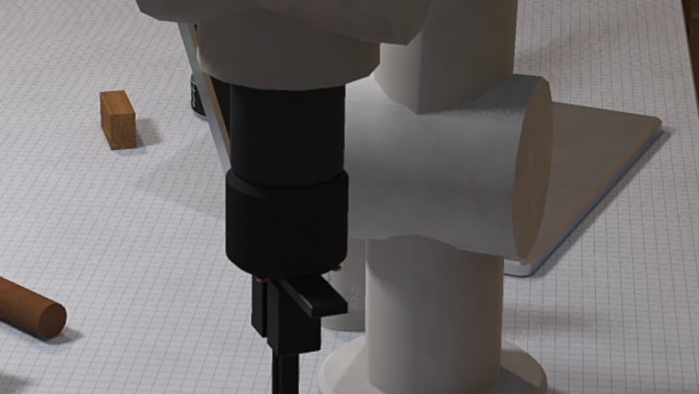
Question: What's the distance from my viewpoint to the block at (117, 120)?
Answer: 5.9ft

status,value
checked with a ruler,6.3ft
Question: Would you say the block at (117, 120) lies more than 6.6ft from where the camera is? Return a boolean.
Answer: false

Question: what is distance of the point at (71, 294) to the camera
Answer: 5.4ft

